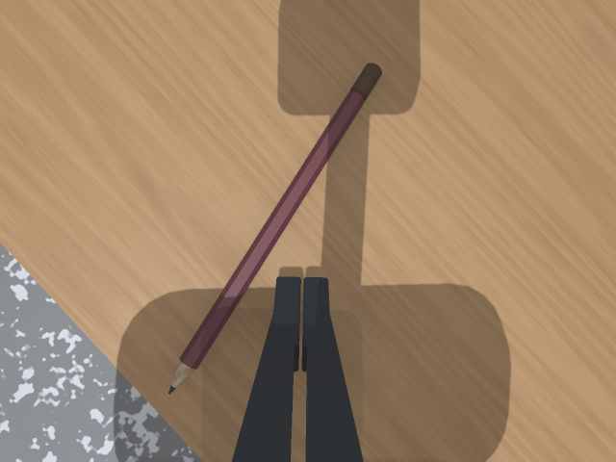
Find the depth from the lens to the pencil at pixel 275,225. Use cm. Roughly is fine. 17cm
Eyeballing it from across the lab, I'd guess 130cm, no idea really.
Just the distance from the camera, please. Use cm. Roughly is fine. 17cm
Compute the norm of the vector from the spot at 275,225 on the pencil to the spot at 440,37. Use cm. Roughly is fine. 10cm
